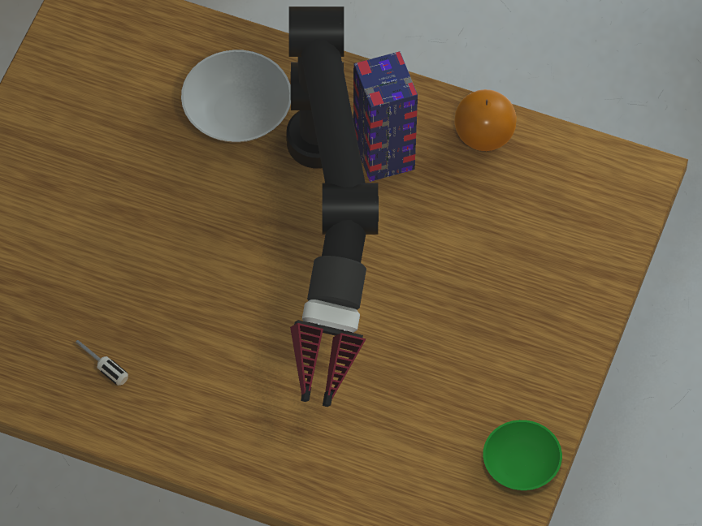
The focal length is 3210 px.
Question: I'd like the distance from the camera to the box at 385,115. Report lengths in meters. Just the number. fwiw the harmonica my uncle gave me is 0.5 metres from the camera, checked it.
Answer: 4.21

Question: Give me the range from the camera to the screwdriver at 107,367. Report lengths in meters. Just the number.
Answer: 4.17

